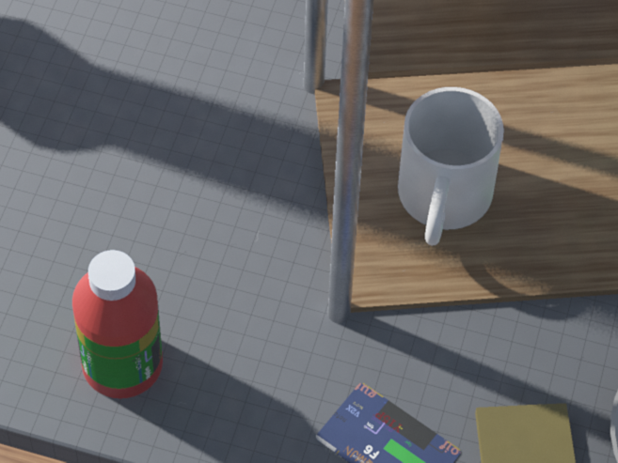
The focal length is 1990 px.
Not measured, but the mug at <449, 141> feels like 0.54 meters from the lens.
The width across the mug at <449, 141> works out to 0.07 meters.
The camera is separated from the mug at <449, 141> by 1.48 meters.
